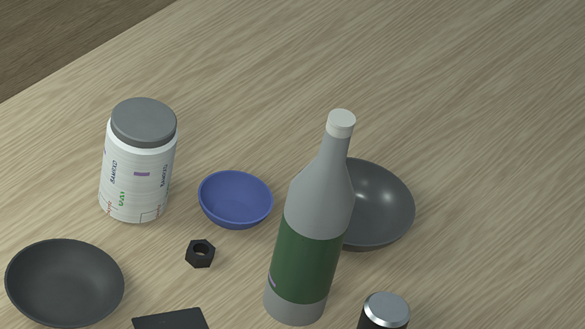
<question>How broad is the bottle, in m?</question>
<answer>0.07</answer>
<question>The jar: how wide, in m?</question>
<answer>0.09</answer>
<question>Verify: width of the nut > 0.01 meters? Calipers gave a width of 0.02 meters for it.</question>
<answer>Yep</answer>
